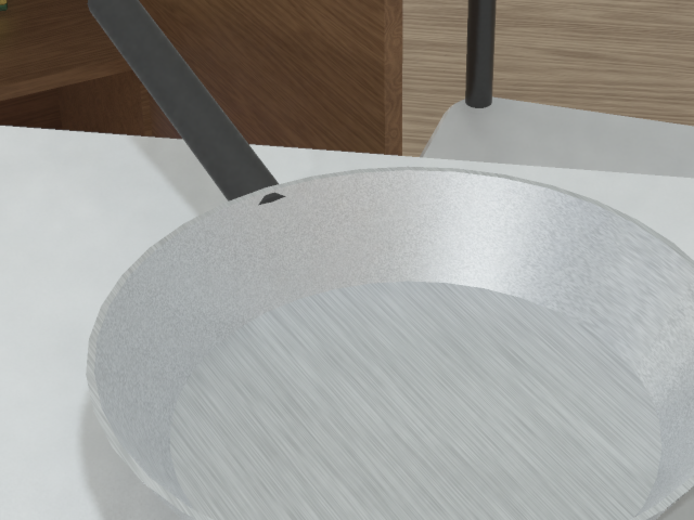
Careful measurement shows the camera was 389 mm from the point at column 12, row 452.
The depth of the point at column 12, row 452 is 389 mm.
